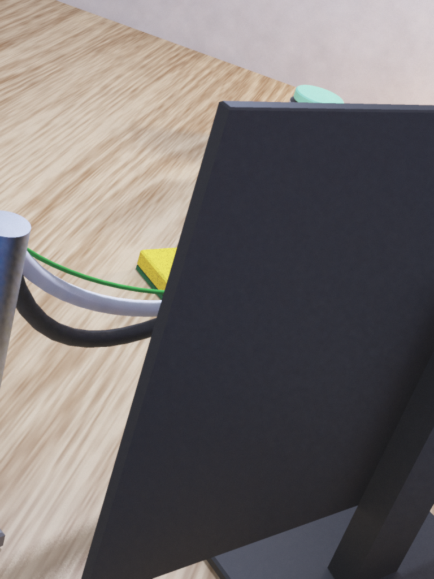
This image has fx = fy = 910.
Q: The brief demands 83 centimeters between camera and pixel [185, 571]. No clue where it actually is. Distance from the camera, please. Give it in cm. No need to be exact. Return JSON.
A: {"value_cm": 68}
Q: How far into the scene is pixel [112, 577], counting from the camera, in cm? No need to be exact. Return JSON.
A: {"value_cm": 54}
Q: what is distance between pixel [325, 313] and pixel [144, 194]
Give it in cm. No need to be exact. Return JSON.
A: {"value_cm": 71}
